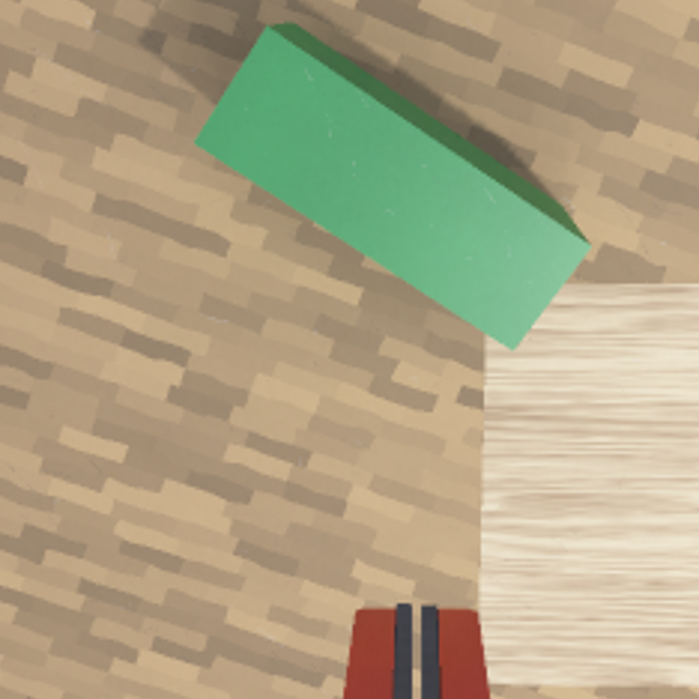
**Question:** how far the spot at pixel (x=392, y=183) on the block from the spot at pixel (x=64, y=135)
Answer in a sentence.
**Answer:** That's roughly 19.3 cm.

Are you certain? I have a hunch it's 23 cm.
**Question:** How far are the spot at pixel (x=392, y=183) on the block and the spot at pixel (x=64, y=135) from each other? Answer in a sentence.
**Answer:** That's roughly 19.3 cm.

